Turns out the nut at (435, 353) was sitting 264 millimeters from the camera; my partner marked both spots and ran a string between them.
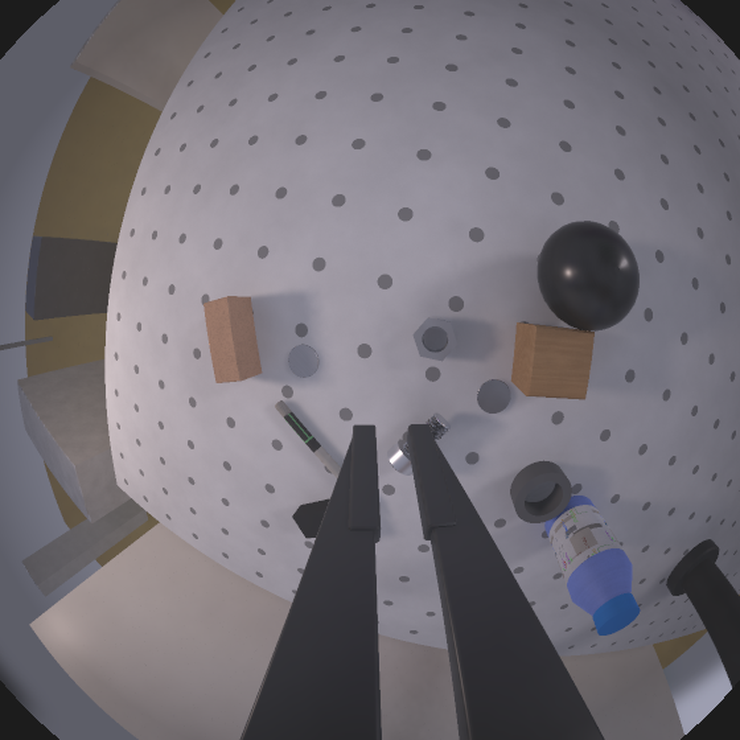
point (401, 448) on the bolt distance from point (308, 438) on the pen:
104 millimeters
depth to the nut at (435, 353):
264 millimeters
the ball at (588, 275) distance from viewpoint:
162 millimeters
